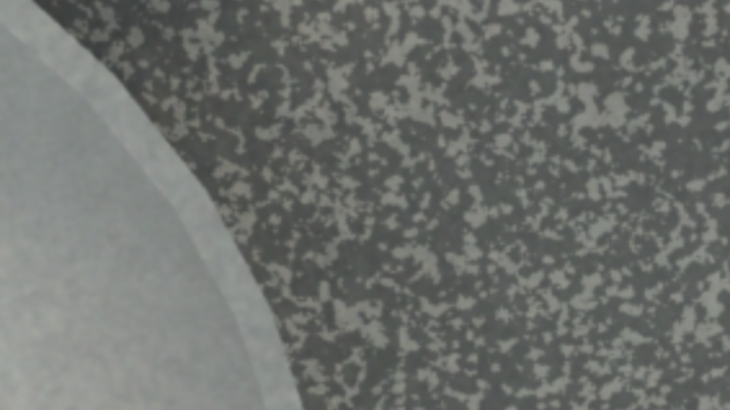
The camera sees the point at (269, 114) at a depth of 5.5 in.
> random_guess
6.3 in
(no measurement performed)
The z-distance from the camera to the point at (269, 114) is 5.5 in.
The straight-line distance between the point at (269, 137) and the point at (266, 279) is 0.6 in.
